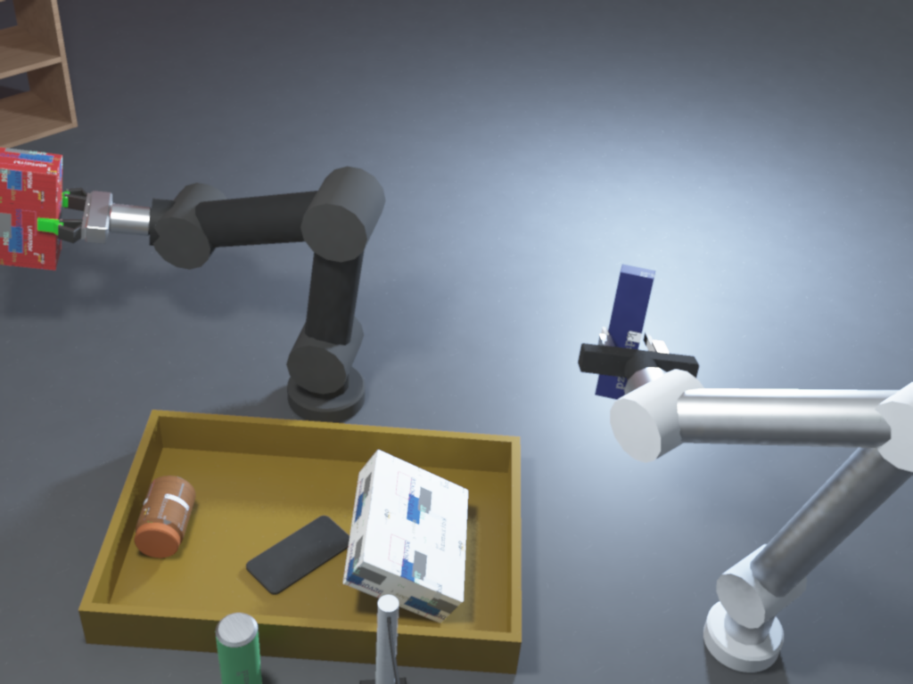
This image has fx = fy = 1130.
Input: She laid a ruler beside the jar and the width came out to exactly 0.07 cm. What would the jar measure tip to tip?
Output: About 0.12 m
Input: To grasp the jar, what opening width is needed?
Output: About 0.07 m, going by the photo. Is 0.07 cm a typo?
